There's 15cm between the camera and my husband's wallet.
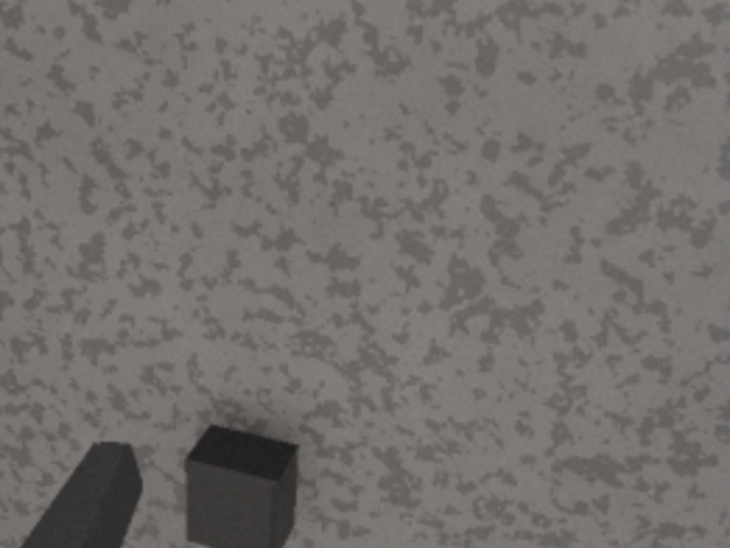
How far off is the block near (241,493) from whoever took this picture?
25.3cm.

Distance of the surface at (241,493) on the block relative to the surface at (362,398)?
4.1cm.

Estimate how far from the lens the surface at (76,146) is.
23.8cm.

